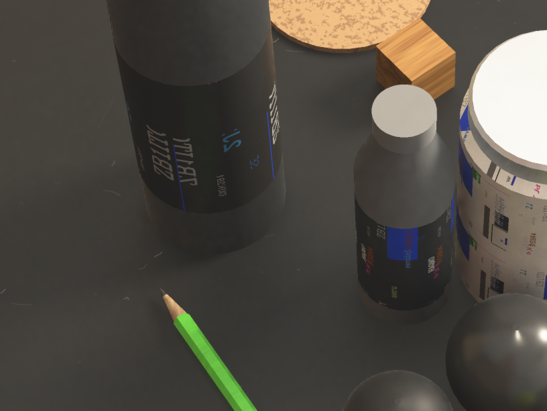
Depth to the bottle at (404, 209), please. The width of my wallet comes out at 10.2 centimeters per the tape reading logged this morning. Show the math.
True size ≈ 4.8 cm
Endpoints: (354, 204), (454, 204)
Size in the image = 454 - 354 = 100 px
Focal length ≈ 2030 px
Distance from the camera = focal length × true size / size in the image = 2030 × 4.8 / 100 = 97.4 cm
